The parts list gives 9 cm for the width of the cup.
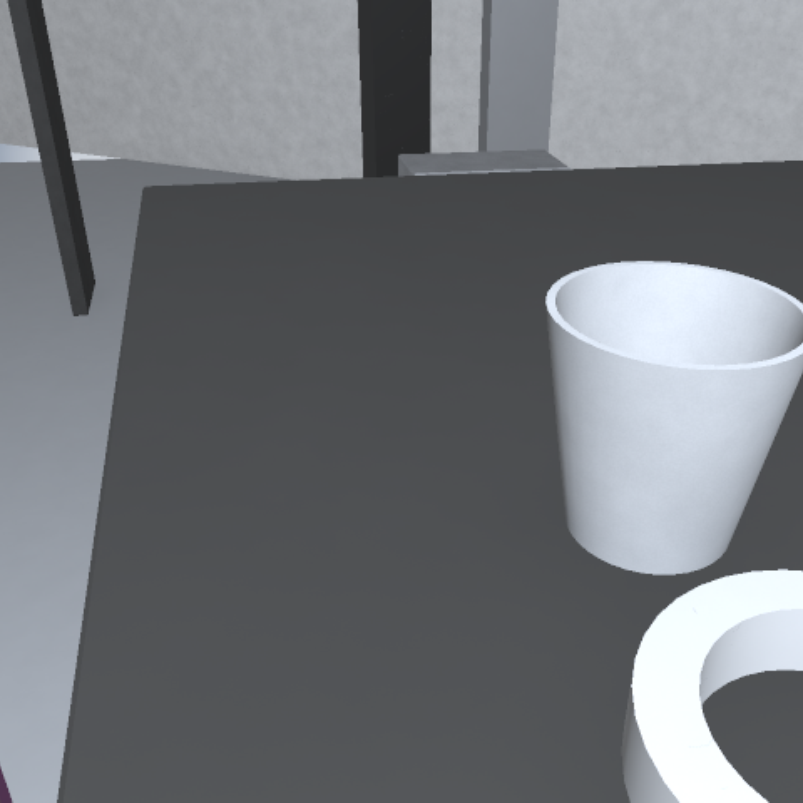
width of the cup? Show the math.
True size = 9.0 cm (from the question)
So the width is 9.0 cm.
